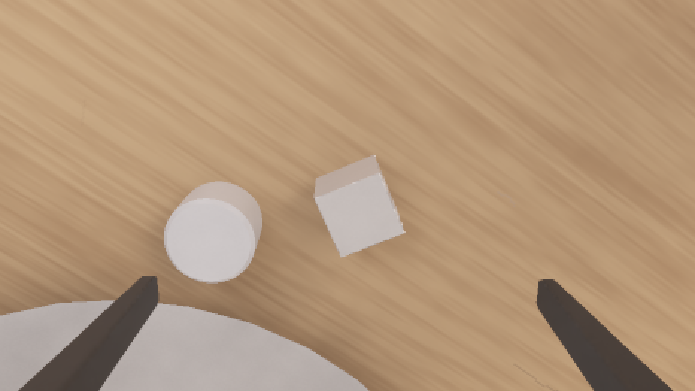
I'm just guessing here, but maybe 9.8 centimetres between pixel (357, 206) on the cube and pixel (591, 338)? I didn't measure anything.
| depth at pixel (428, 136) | 17.9 centimetres |
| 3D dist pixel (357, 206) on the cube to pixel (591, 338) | 7.7 centimetres |
